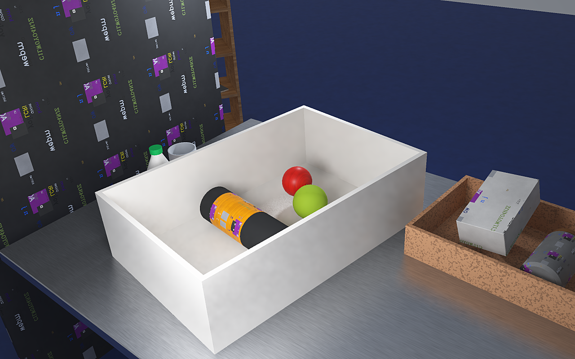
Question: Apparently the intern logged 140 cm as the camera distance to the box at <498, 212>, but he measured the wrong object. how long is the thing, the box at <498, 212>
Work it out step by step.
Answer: Distance ≈ 115.4 cm
Endpoints: (475, 247), (520, 176)
Apparent span = sqrt((520 - 475)^2 + (247 - 176)^2) = 84 px
Focal length ≈ 560 px
True span = distance * apparent span / focal length = 115.4 * 84 / 560 = 17.3 cm
